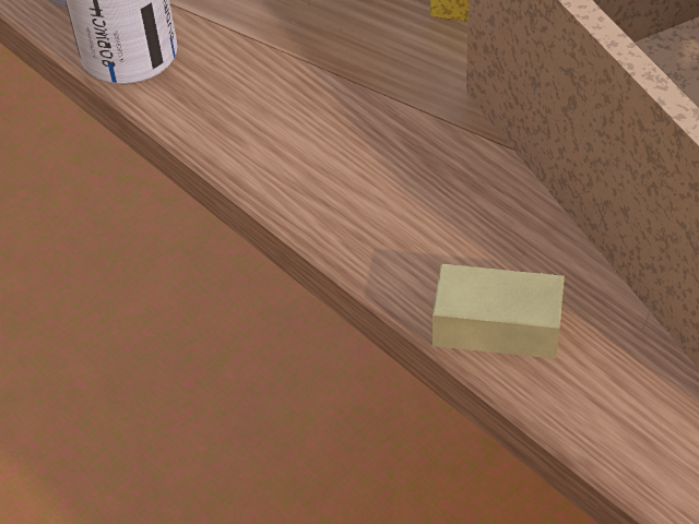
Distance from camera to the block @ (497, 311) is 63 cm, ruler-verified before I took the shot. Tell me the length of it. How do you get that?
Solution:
Distance ≈ 63.0 cm, as given
Endpoints: (434, 304), (559, 317)
Size in the image = √((559 - 434)² + (317 - 304)²) = 126 px
Focal length ≈ 1390 px
Physical size = distance · size in the image / focal length = 63.0 · 126 / 1390 = 5.7 cm
